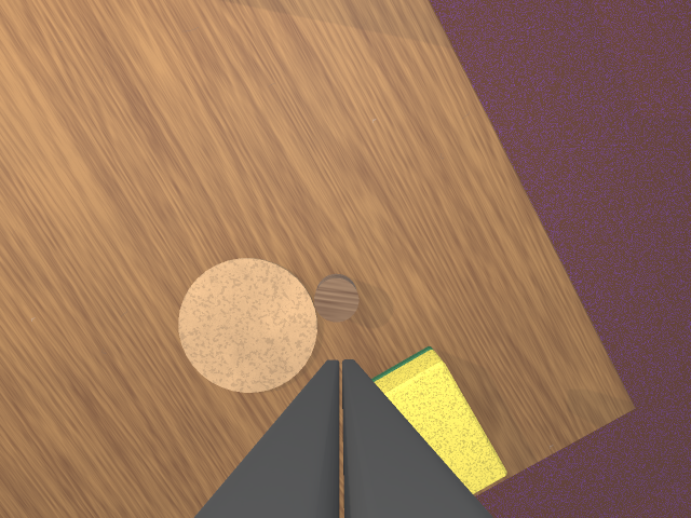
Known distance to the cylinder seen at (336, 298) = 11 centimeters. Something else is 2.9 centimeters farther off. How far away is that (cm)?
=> 13.9 centimeters
